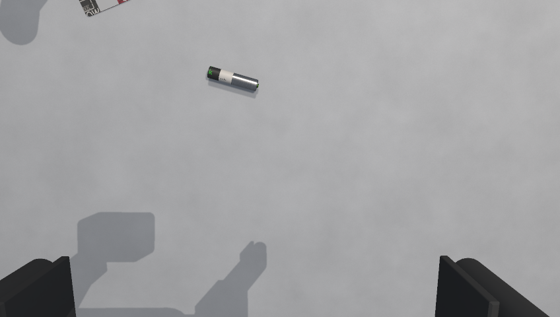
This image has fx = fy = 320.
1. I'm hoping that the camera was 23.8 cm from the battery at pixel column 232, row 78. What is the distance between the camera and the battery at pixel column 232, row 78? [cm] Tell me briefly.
Around 27.8 cm.
